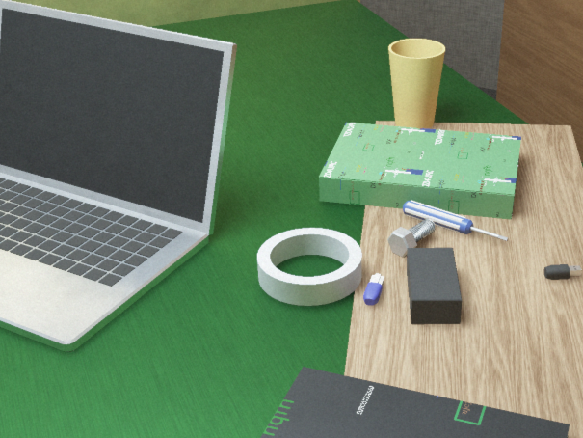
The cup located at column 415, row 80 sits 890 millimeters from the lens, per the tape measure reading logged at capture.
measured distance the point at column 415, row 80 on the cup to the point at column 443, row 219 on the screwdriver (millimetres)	187
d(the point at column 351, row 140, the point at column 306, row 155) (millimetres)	52
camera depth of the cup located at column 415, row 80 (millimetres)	890
